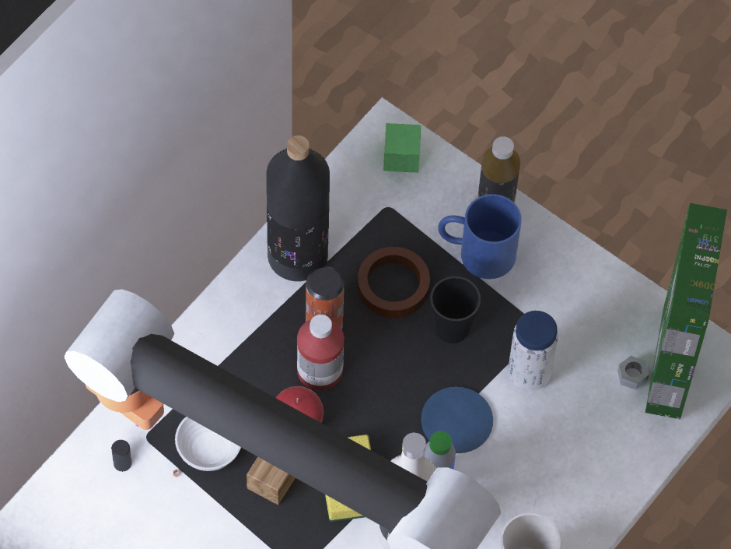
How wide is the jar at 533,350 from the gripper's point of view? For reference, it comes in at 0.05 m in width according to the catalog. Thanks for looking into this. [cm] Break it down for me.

True size = 5.0 cm (your figure)
There's nothing to calculate: the width is 5.0 cm.
